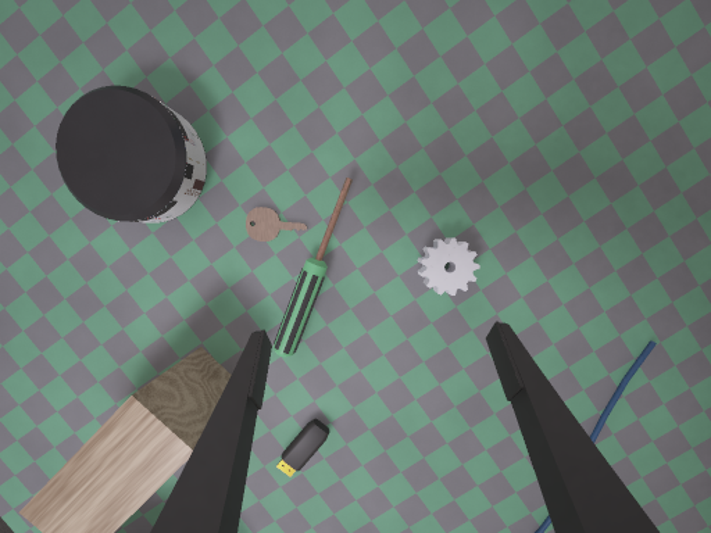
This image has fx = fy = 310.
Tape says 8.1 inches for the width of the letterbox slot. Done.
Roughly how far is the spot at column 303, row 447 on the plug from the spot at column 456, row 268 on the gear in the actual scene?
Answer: 7.1 inches
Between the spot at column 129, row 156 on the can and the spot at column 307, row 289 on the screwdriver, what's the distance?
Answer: 5.5 inches
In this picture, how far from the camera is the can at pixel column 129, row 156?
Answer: 7.6 inches
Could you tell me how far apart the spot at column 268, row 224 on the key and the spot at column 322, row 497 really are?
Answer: 9 inches
